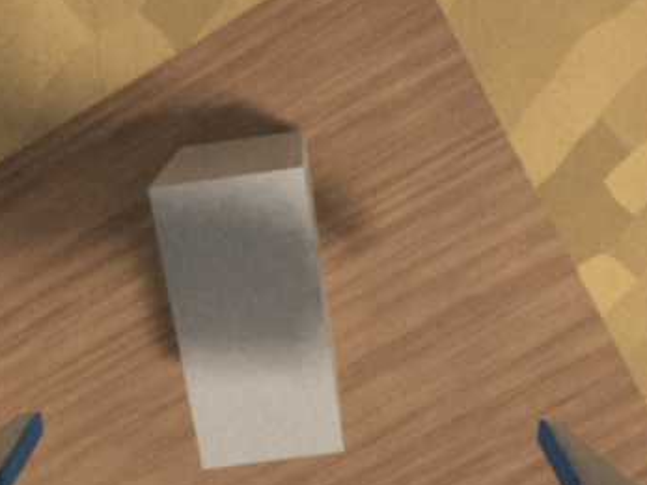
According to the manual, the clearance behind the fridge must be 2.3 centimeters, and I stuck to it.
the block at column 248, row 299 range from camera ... 20.1 centimeters
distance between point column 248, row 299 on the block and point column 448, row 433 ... 10.2 centimeters
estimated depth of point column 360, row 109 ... 24.5 centimeters
